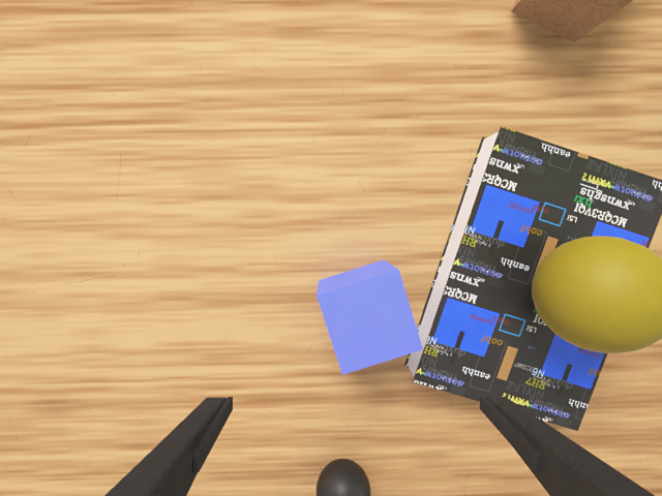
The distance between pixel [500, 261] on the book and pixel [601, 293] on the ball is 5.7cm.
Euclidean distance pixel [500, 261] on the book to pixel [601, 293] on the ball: 5.7cm
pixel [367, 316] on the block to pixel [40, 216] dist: 22.2cm
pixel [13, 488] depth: 23.4cm
